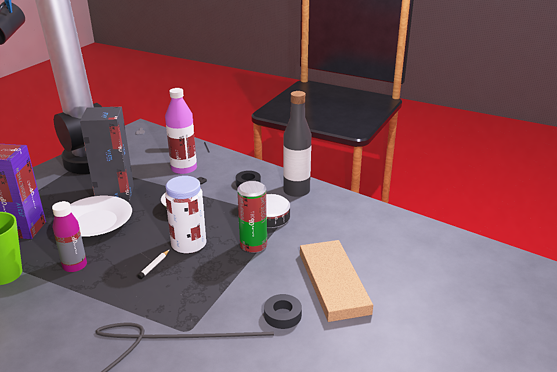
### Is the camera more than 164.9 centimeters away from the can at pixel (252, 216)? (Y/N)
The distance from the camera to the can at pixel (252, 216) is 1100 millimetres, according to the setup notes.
N

